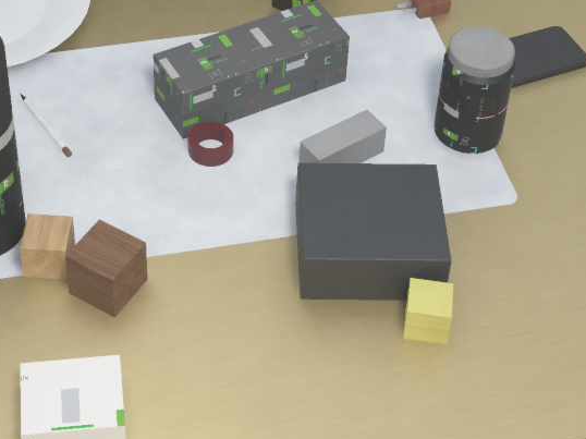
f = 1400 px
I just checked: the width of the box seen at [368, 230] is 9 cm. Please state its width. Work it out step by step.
True size = 9.0 cm (from the question)
So the width is 9.0 cm.
